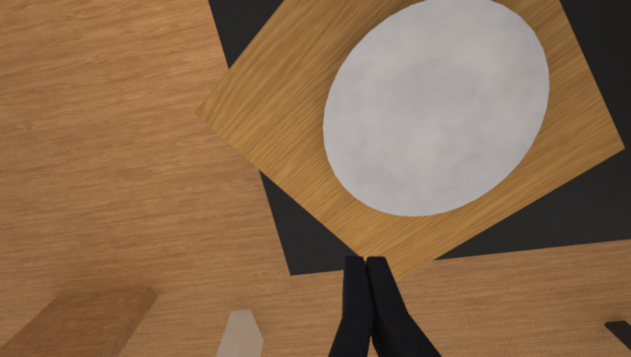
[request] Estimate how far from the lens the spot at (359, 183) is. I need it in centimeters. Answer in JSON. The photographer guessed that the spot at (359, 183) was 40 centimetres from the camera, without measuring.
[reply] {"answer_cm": 32.7}
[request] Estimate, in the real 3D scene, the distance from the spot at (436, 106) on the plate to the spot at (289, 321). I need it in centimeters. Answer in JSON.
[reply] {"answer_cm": 192.8}
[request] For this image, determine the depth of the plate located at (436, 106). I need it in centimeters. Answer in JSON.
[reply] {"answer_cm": 29.2}
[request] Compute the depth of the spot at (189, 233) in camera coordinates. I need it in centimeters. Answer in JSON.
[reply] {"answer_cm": 145.9}
